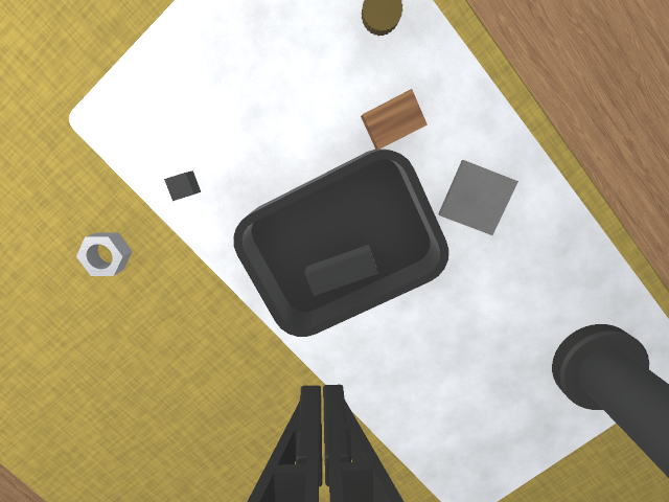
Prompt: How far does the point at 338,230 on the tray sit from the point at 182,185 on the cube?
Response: ~15 cm.

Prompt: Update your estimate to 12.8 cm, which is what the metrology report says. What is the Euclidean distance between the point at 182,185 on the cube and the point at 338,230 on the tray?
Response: 12.8 cm.

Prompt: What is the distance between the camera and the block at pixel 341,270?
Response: ~34.3 cm.

